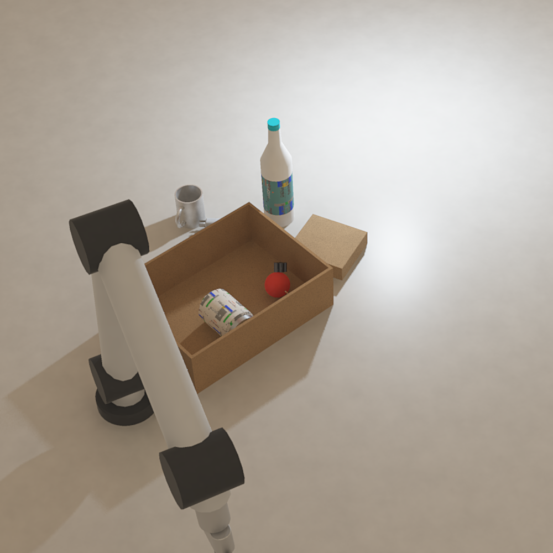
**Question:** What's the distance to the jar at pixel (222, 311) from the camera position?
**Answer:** 2.86 metres.

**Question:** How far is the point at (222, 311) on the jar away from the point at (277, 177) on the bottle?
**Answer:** 0.38 metres.

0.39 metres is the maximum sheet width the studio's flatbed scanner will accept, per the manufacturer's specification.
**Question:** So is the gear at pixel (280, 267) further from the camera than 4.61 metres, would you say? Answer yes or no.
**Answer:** No.

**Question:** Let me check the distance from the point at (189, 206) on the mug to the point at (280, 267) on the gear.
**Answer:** 0.31 metres.

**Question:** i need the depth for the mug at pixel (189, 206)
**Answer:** 3.12 metres.

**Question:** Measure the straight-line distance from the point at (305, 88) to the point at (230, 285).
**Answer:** 0.77 metres.

